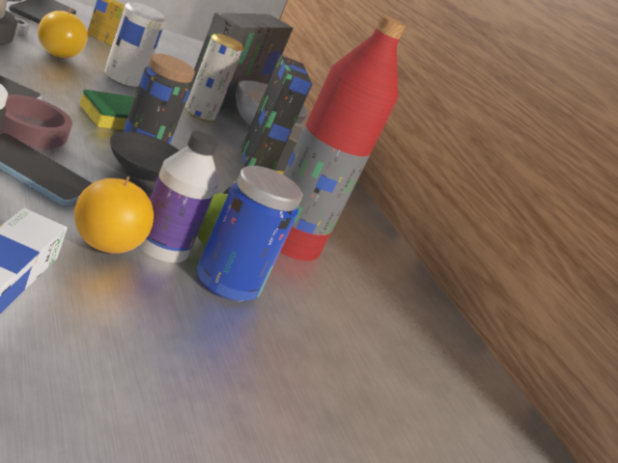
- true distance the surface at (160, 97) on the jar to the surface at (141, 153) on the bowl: 8 centimeters
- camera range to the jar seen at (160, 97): 105.3 centimeters
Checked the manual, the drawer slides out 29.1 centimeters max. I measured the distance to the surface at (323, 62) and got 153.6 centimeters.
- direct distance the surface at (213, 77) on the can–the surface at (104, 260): 51.9 centimeters
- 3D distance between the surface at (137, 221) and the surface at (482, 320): 47.5 centimeters
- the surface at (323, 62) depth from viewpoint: 153.6 centimeters
